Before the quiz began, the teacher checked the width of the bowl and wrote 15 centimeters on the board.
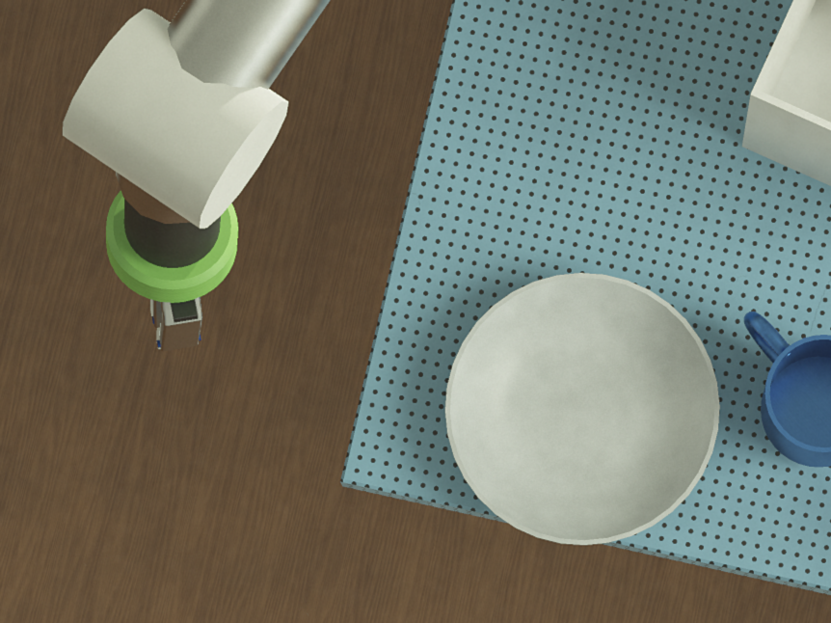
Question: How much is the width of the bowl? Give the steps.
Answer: Real span = 15.0 cm, as given
Answer: 15.0 cm
